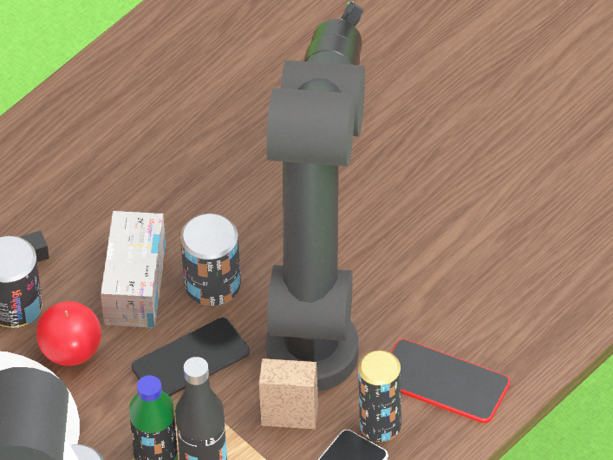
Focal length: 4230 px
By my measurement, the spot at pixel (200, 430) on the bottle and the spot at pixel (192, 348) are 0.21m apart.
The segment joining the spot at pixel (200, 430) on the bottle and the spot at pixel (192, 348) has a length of 0.21m.
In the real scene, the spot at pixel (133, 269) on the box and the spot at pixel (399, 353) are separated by 0.3m, point to point.
